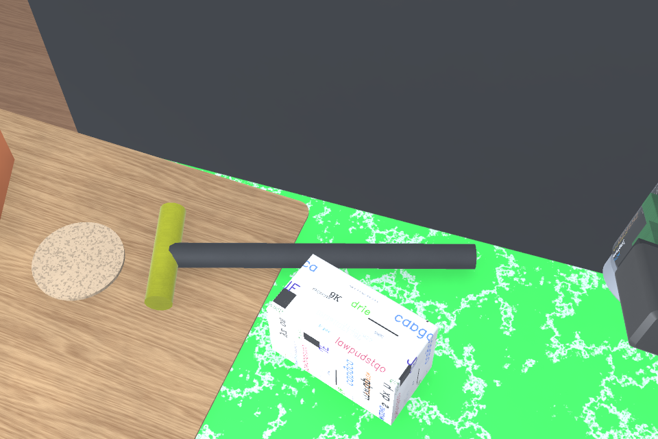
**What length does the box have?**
The span of the box along its longest direction is 0.146 m.

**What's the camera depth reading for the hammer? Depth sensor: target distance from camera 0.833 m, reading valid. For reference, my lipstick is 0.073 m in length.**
The hammer has a depth from the camera of 0.833 m.

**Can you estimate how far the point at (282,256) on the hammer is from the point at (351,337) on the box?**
The distance from the point at (351,337) on the box to the point at (282,256) on the hammer is 0.145 m.

